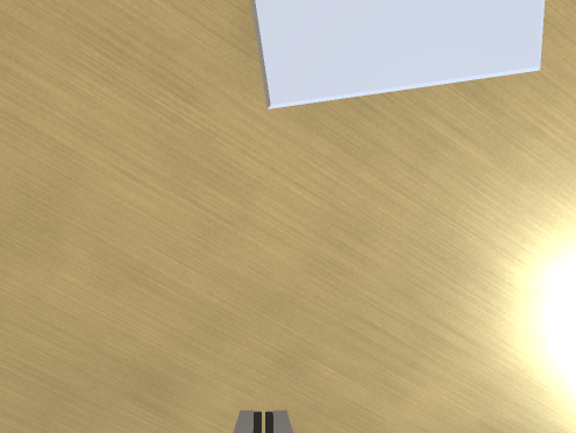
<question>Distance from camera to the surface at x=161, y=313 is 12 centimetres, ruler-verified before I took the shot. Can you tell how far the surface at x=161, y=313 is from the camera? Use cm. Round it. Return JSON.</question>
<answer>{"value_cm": 12}</answer>
